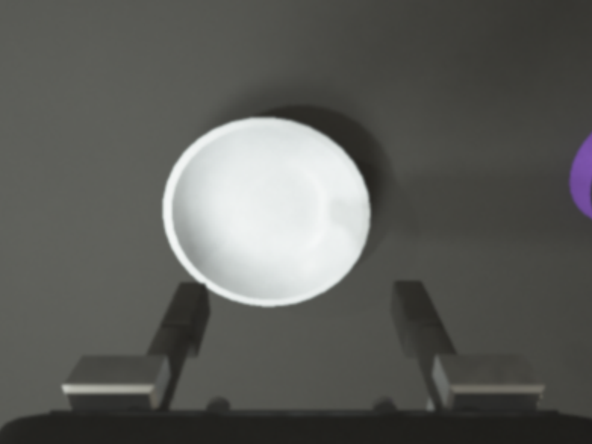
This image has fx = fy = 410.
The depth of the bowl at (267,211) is 0.203 meters.
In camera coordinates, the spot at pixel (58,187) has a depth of 0.202 meters.
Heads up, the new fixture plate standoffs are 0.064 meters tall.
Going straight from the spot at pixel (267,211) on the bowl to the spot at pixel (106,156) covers 0.082 meters.
